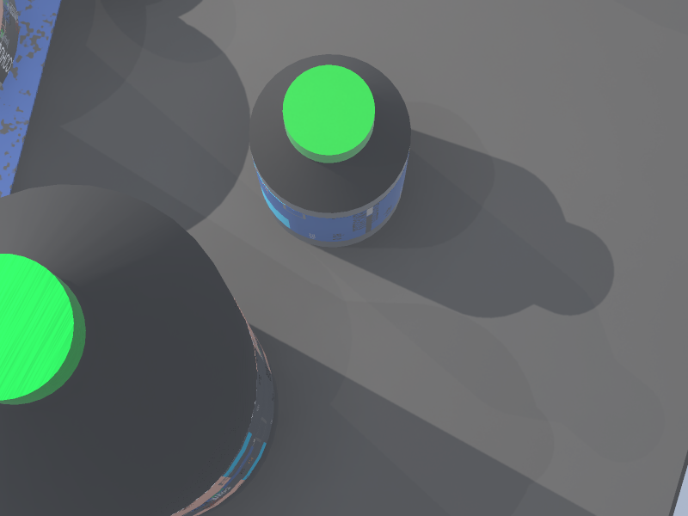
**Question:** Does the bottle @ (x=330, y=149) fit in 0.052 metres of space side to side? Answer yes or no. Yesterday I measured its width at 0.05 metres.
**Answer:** Yes

